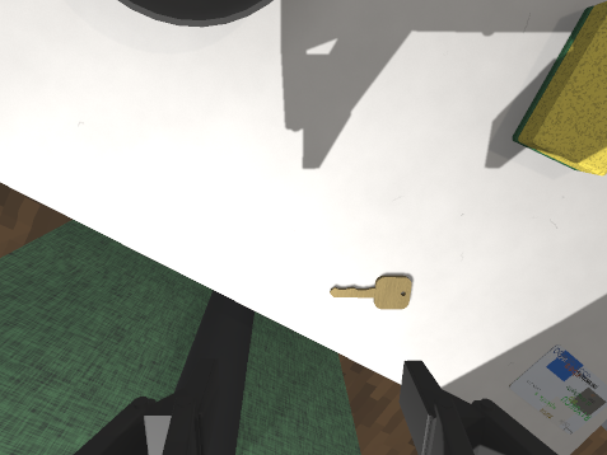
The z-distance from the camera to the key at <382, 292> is 27.9 centimeters.
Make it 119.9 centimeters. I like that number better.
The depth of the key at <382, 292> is 27.9 centimeters.
